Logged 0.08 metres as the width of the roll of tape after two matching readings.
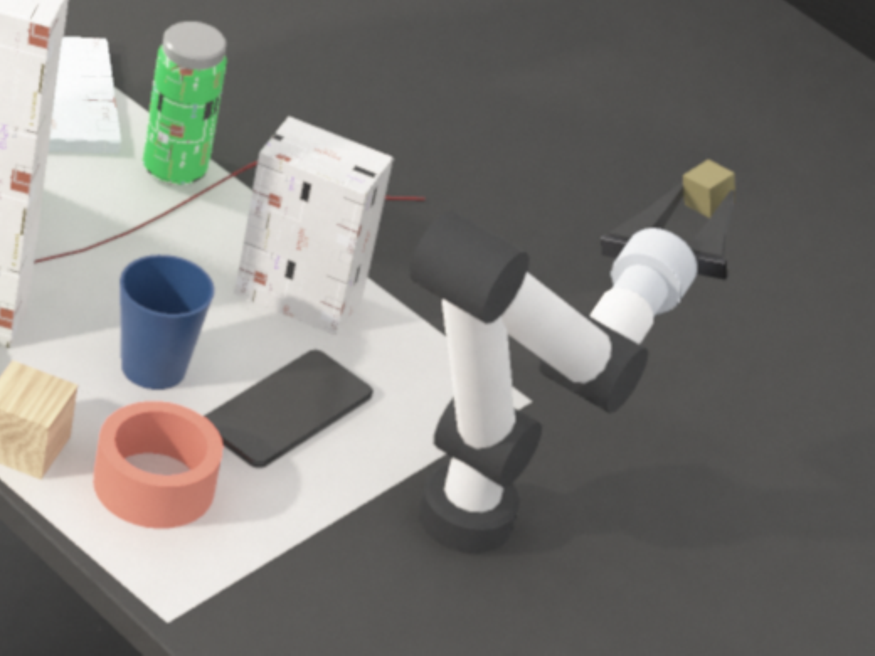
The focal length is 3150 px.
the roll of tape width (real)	0.08 metres
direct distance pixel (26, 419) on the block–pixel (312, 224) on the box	0.26 metres
